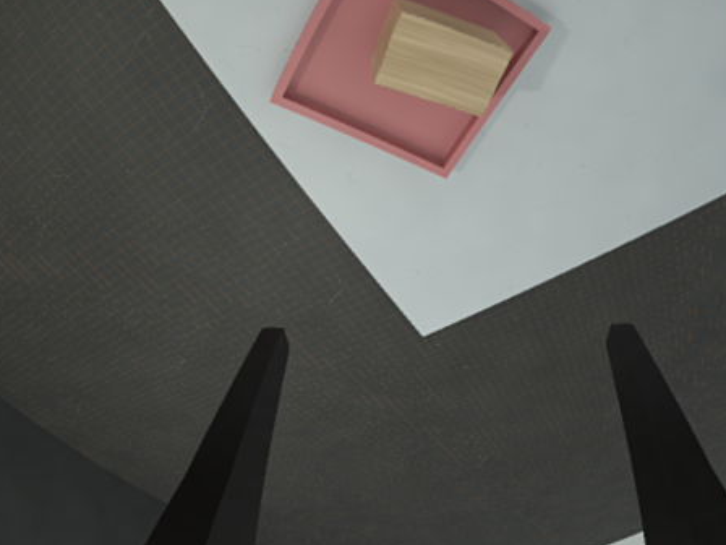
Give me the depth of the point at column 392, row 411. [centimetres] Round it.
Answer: roughly 54 cm
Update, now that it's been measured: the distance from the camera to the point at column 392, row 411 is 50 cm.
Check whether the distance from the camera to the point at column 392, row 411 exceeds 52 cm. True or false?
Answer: false
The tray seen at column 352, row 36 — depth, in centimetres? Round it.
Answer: roughly 26 cm
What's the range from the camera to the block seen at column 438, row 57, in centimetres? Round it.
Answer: roughly 23 cm
